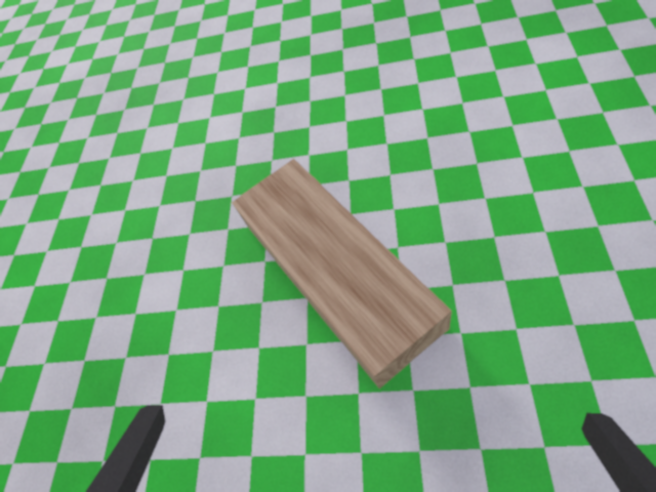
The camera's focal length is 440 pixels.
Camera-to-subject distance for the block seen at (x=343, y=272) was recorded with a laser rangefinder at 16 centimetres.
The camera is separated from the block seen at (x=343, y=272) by 16 centimetres.
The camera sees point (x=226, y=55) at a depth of 27.1 centimetres.
